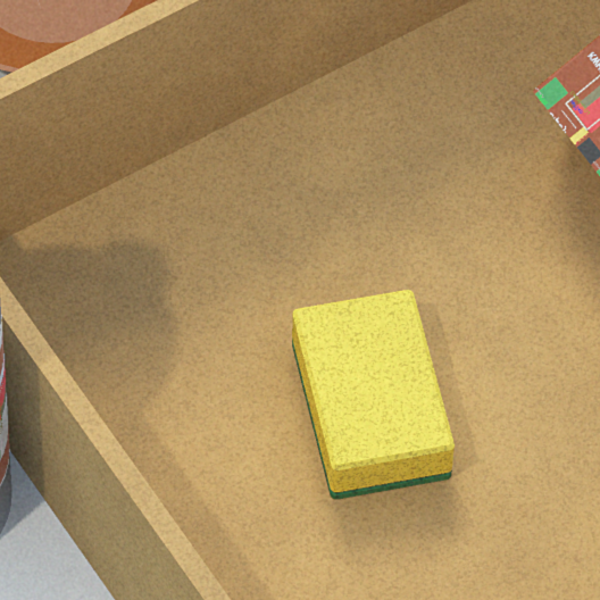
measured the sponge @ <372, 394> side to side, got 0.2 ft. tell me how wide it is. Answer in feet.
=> 0.2 ft.
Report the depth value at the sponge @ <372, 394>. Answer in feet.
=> About 7.4 ft.
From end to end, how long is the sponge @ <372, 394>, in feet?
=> About 0.3 ft.
